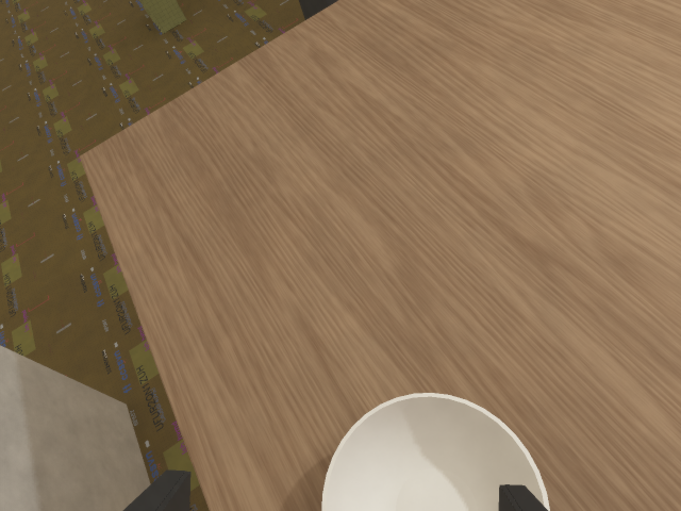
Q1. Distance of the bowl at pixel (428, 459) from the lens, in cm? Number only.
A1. 38.3

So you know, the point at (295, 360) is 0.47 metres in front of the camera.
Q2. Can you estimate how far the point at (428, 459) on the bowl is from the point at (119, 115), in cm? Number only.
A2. 196.6

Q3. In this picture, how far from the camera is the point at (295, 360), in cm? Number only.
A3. 47

